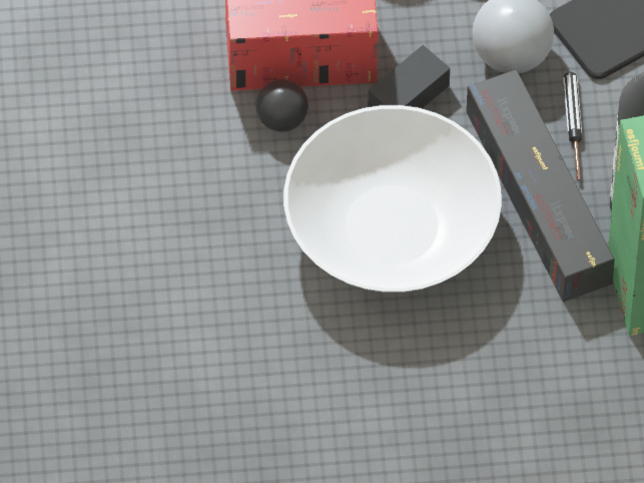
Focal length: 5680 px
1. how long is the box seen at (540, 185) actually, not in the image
0.2 metres
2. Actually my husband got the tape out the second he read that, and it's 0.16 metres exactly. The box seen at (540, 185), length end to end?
0.16 metres
